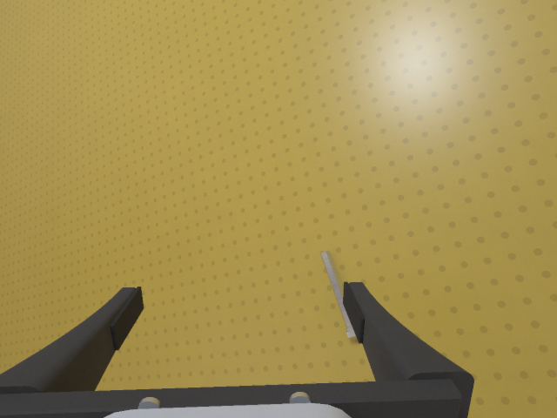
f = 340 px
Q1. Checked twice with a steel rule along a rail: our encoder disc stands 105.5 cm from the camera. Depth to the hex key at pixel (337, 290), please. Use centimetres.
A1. 20.1

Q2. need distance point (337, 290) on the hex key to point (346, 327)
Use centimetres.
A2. 2.2

